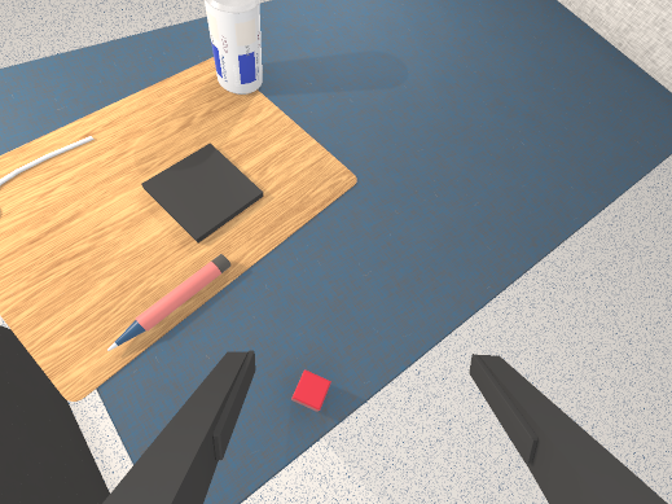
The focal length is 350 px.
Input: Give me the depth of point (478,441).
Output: around 1.092 metres
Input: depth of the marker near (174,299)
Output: around 0.369 metres
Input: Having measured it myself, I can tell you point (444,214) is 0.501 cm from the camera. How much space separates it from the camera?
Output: I think there's been a mix-up: it looks like 0.501 metres, not 0.501 cm.
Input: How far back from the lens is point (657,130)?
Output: around 0.667 metres
